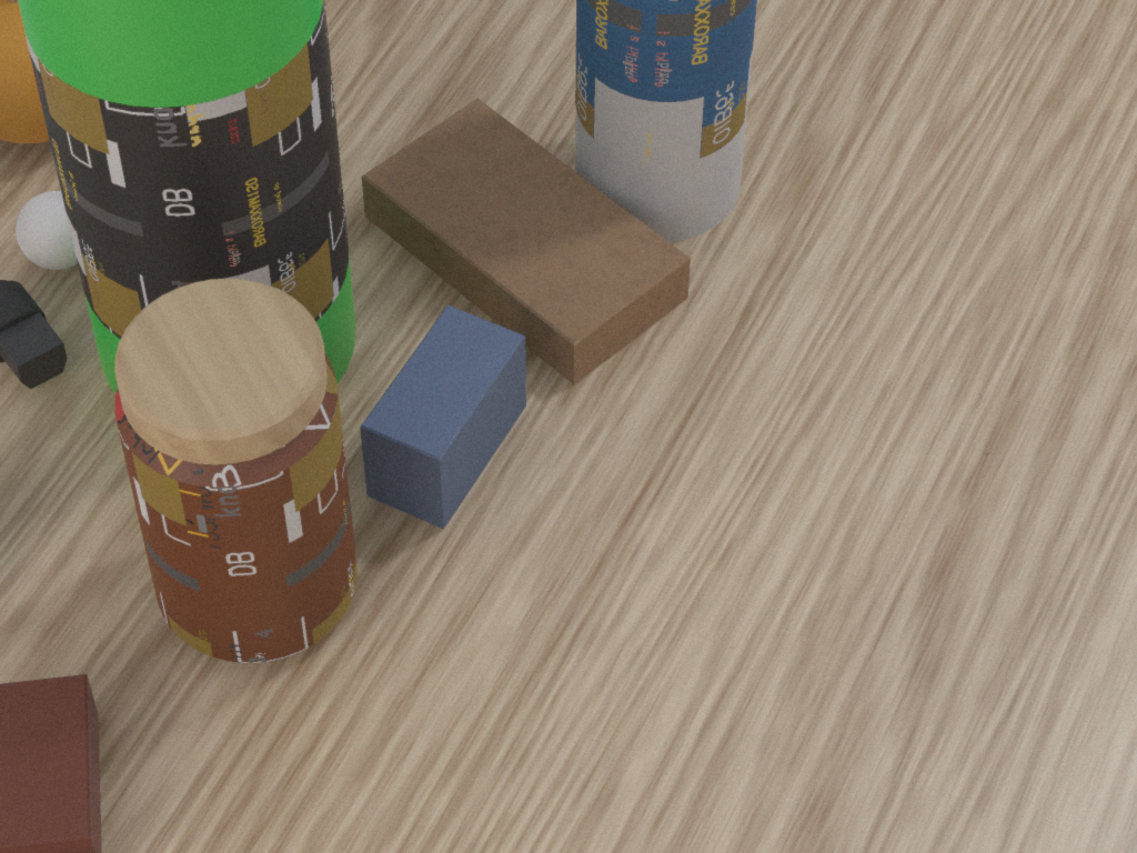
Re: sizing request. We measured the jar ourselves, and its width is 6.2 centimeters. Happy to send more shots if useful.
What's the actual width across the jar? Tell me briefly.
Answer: I'll go with the given 6.2 centimeters.
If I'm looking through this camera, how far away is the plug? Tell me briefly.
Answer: The depth is 83.2 centimeters.
